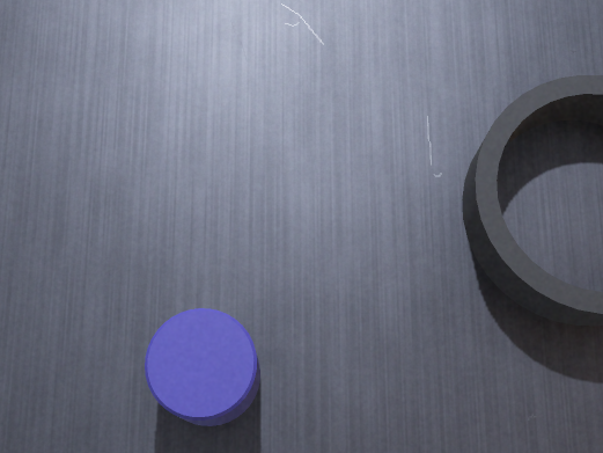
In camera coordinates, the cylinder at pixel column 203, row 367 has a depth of 27.1 cm.
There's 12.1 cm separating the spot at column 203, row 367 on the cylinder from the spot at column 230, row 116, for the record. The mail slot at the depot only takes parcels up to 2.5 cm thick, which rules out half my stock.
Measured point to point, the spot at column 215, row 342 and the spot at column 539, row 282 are 12.6 cm apart.
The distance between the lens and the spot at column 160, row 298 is 34.2 cm.
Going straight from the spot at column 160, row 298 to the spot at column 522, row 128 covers 16.9 cm.
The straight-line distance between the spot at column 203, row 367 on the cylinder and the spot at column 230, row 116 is 12.1 cm.
